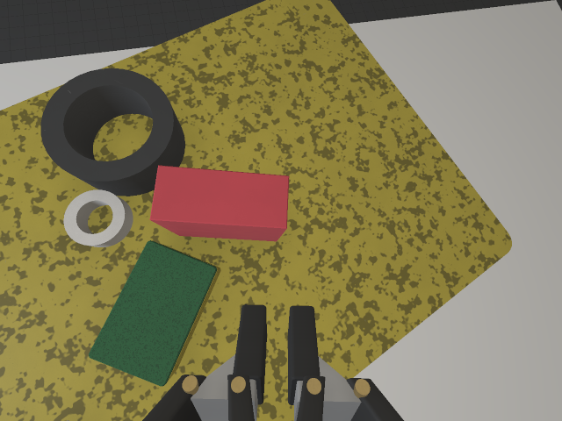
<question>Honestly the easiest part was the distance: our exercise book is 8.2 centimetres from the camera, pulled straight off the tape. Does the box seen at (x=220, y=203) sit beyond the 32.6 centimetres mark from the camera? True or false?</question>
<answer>False</answer>
